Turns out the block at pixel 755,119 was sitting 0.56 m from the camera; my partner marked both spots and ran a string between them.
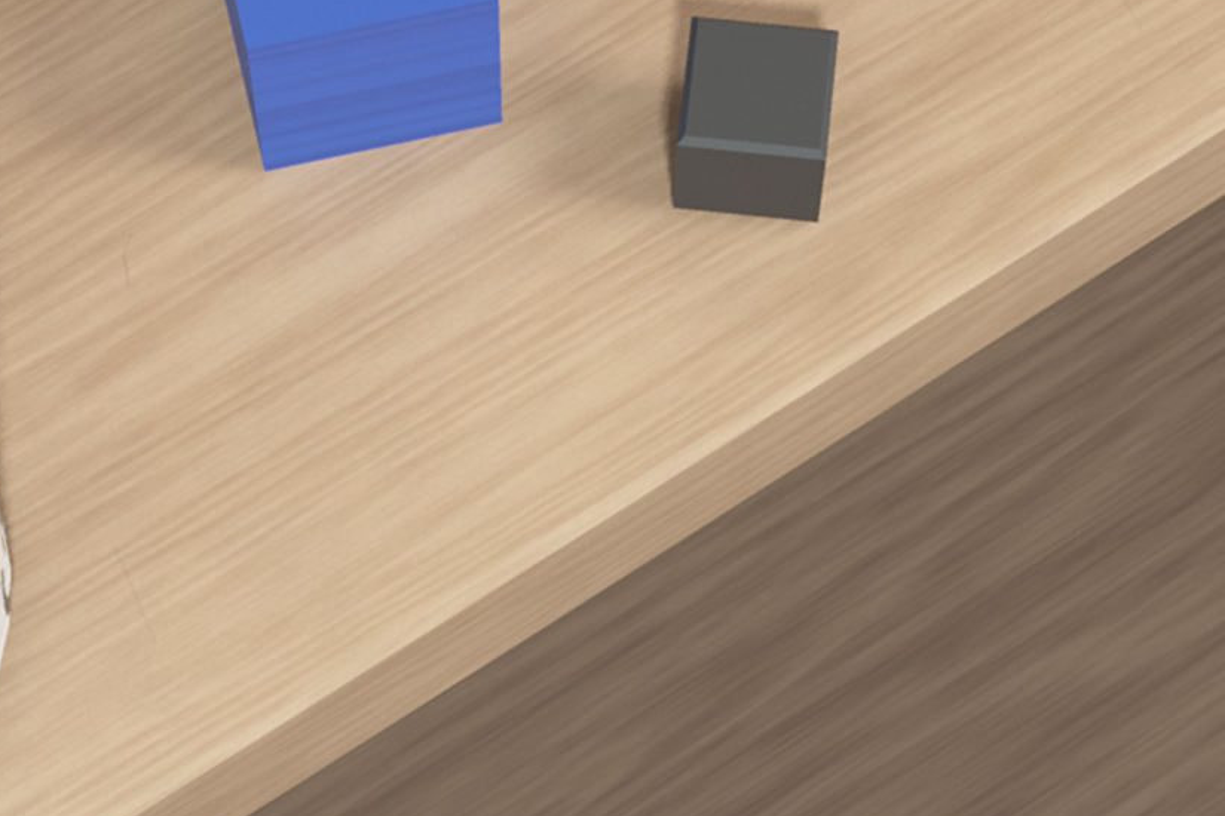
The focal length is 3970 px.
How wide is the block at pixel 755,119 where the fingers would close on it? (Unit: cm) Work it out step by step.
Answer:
Distance ≈ 56.0 cm (from the question)
Edges: (680, 111), (829, 126)
Size in the image = sqrt((829 - 680)^2 + (126 - 111)^2) = 150 px
Real size = distance * size in the image / focal length = 56.0 * 150 / 3970 = 2.1 cm
